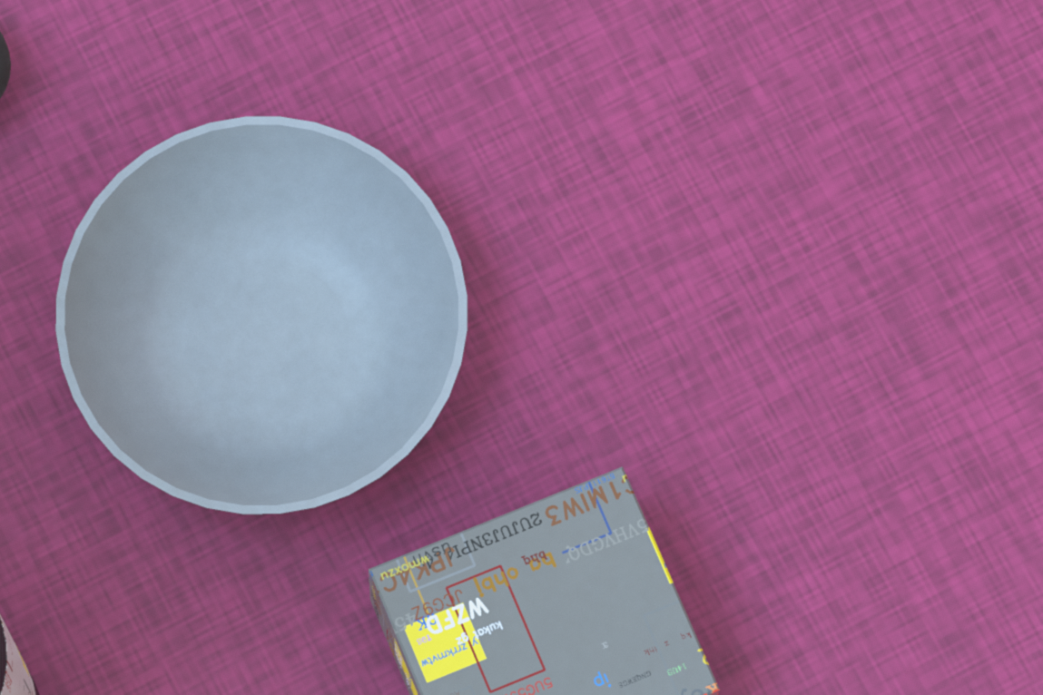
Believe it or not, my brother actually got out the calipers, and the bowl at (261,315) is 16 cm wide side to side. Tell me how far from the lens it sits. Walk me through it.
Real span = 16.0 cm (as stated)
Edge pixels: (56, 315), (466, 315)
Apparent span = 466 − 56 = 410 px
Focal length ≈ 4260 px
Depth = focal length × real span ÷ apparent span = 4260 × 16.0 ÷ 410 = 166.2 cm
